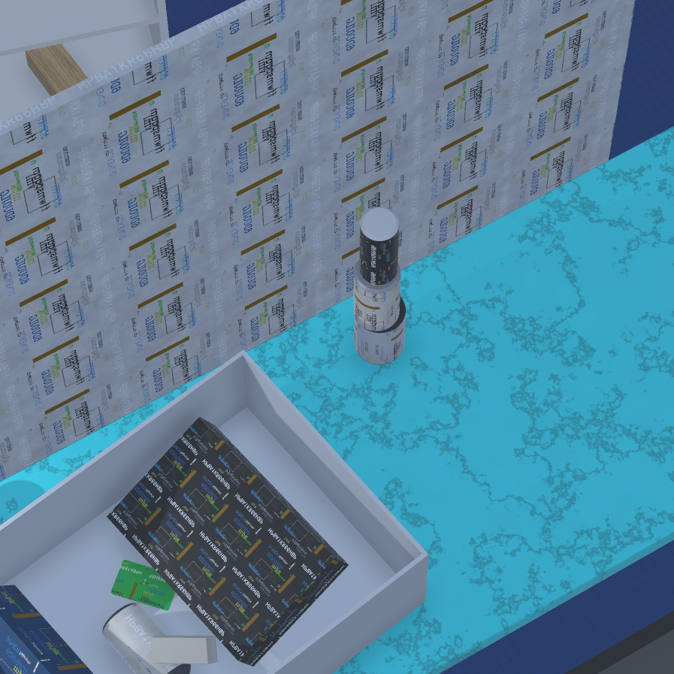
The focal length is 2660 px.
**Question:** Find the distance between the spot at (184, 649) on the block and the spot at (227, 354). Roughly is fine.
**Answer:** Close to 1 m.

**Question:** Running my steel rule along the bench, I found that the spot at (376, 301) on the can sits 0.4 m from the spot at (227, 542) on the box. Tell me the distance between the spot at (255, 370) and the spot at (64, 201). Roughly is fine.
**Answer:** It comes to 0.4 m.

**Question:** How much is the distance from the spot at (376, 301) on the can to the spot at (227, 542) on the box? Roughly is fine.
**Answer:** 0.4 m

